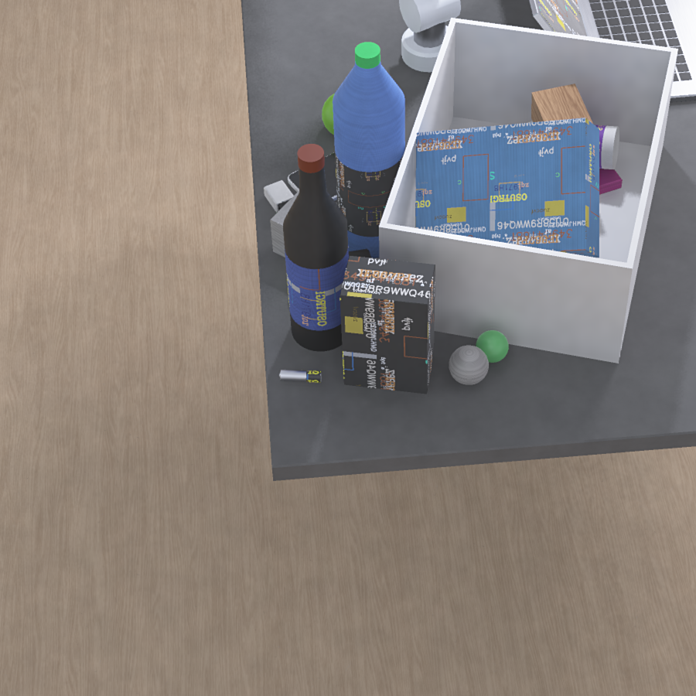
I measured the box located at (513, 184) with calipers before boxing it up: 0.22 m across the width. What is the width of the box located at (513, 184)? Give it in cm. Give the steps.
Actual span = 22.0 cm (given)
Answer: 22.0 cm
